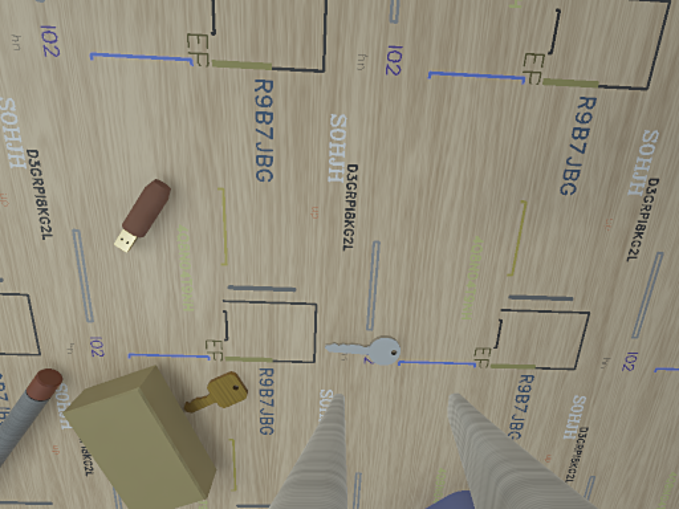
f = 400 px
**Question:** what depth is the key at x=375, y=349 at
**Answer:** It's 25.7 centimeters away.

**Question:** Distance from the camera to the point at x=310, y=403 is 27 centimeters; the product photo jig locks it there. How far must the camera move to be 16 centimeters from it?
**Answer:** That comes to 11 centimeters.

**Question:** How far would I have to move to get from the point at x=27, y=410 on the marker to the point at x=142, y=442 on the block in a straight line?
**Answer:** It comes to 7.6 centimeters.

